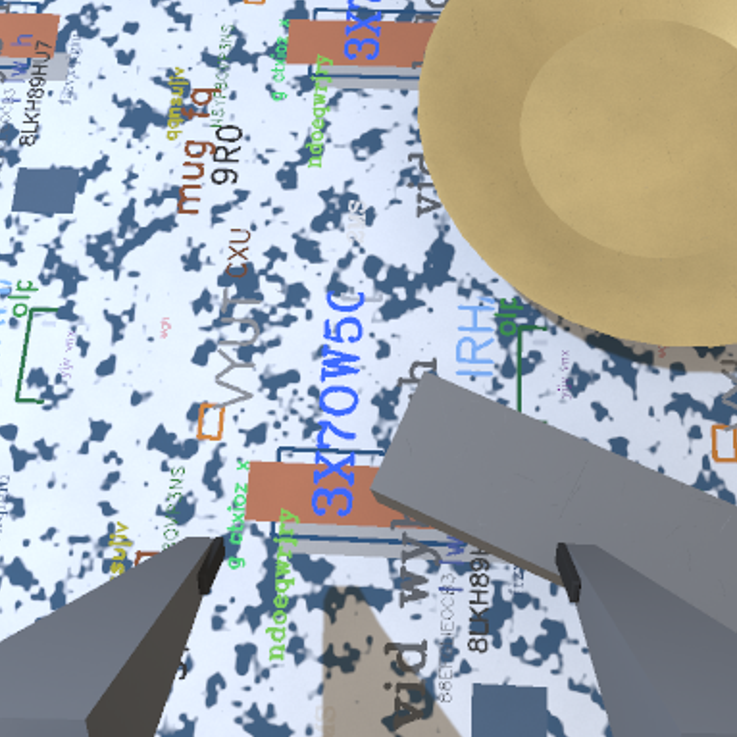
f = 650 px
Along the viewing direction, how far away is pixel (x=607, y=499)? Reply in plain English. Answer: 15.6 cm.
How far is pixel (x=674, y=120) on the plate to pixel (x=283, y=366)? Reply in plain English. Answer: About 15.8 cm apart.
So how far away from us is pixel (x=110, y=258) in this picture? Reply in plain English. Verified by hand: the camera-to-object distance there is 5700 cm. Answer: Roughly 23.1 cm. The 5700 cm figure must have the wrong number or unit.
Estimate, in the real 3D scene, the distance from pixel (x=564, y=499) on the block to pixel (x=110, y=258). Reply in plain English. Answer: The distance is about 16.9 cm.
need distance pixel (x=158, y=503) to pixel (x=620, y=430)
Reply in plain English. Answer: Somewhere around 14.8 cm.
